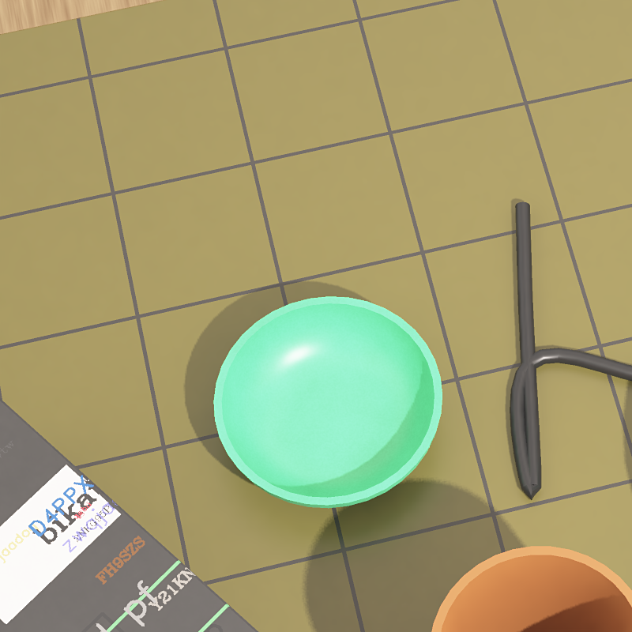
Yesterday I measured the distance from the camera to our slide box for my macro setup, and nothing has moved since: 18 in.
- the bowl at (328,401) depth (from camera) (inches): 32.4
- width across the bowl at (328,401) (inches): 3.4
